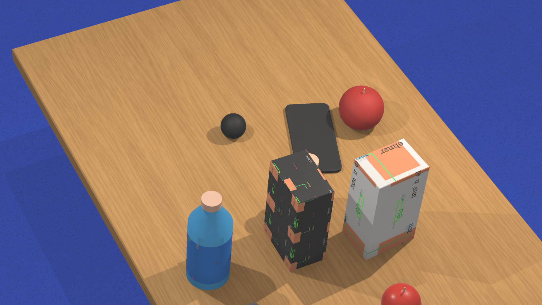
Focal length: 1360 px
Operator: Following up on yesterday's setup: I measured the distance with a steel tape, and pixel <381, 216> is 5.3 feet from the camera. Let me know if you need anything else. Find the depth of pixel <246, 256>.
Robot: 5.4 feet
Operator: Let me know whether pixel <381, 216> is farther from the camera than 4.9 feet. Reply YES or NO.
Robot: YES
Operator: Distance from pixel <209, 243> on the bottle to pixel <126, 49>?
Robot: 1.4 feet
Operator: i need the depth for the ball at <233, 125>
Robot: 5.8 feet
